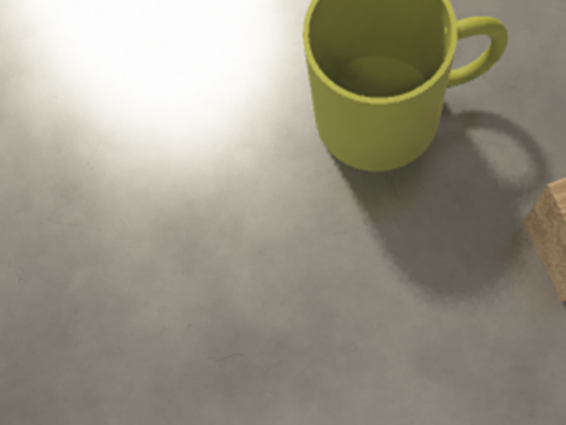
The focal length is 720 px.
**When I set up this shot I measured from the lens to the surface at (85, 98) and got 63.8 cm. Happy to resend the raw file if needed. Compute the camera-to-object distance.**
63.8 cm.

